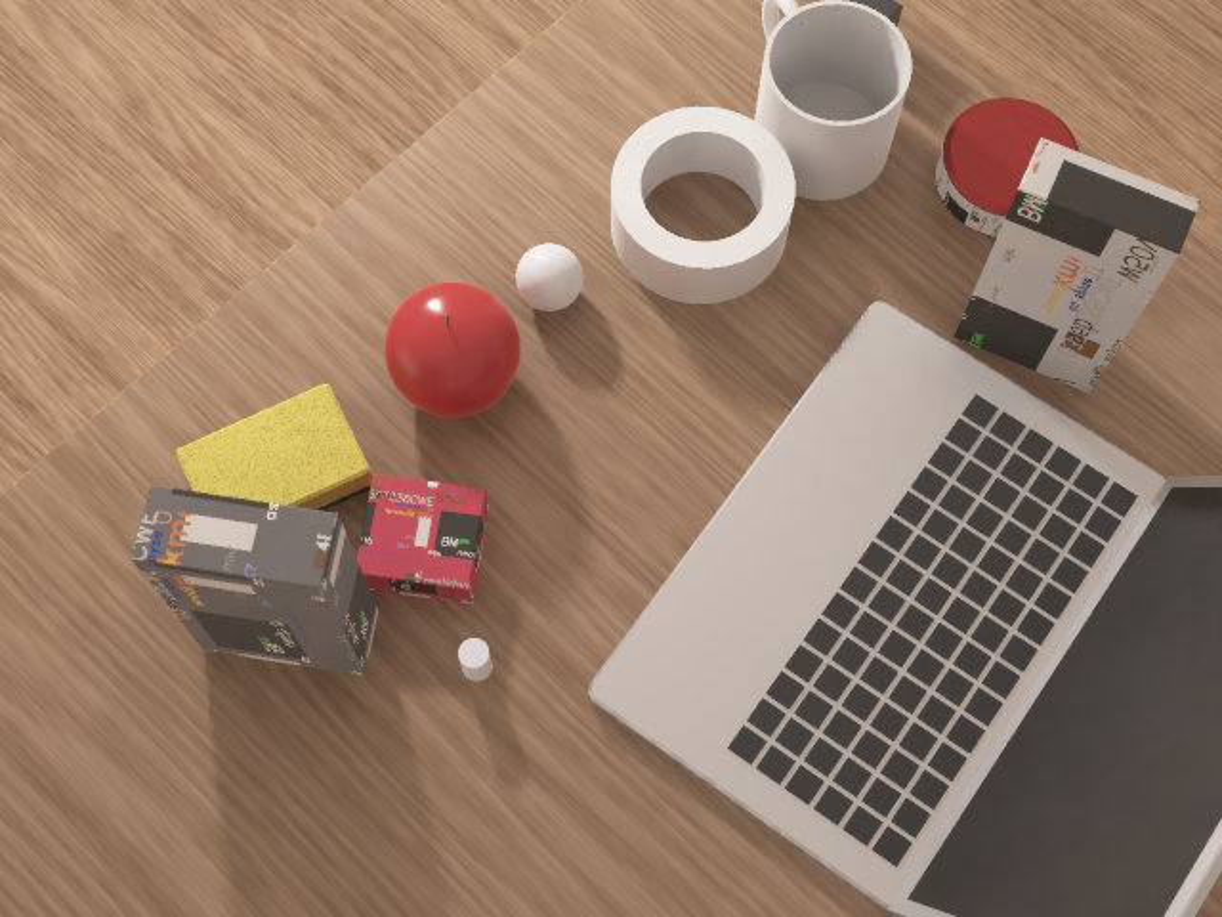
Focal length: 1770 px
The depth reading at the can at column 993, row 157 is 1089 millimeters.
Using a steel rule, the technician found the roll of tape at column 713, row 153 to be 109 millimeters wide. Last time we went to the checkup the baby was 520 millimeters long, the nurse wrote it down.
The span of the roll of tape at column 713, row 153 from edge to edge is 109 millimeters.
